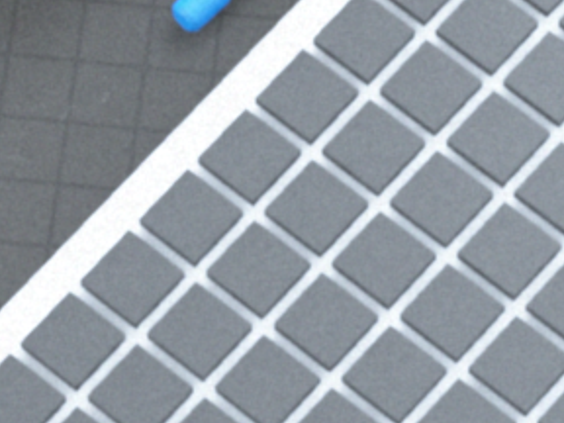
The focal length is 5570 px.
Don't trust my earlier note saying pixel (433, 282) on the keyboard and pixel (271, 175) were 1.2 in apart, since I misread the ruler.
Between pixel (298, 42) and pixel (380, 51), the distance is 0.7 in.
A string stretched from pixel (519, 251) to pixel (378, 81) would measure 2 in.
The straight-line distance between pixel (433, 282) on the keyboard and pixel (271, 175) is 1.7 in.
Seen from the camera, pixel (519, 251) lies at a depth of 46.7 in.
